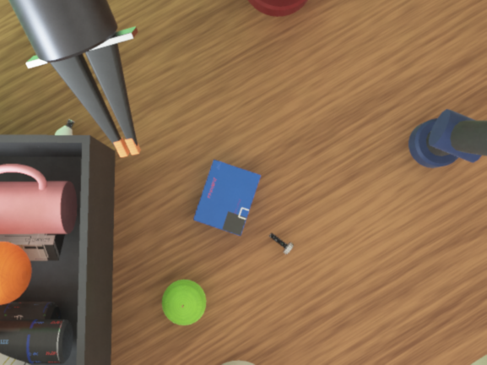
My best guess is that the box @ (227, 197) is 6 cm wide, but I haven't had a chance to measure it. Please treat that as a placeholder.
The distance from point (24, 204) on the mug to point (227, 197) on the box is 28 cm.
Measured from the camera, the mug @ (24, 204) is 69 cm away.
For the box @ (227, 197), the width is 7 cm.
